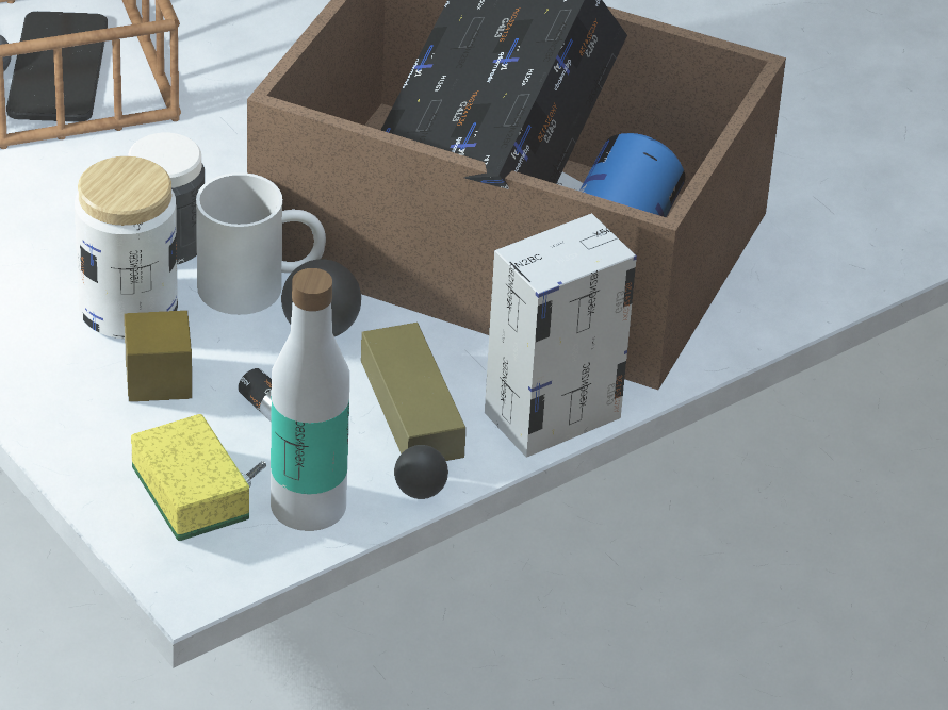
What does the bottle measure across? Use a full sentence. Measured across, the bottle comes to 0.06 meters.
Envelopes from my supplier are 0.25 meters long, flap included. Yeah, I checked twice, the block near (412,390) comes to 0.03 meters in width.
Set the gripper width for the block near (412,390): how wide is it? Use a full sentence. Measured across, the block near (412,390) comes to 0.03 meters.
